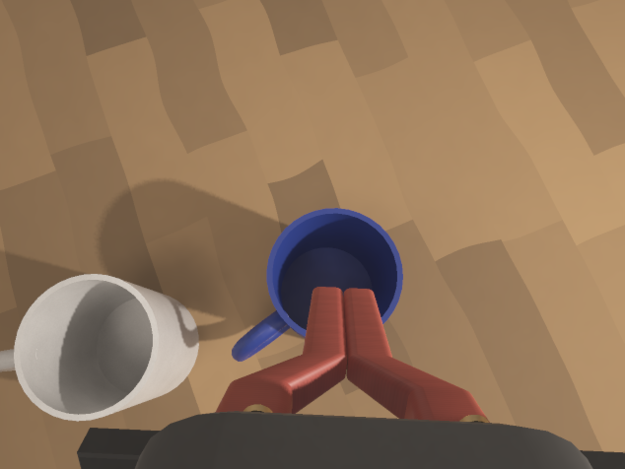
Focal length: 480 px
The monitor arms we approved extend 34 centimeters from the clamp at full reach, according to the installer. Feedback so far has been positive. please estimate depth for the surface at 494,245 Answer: About 35.6 centimeters from the camera.
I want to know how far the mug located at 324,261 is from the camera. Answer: The mug located at 324,261 sits about 34.7 centimeters away.
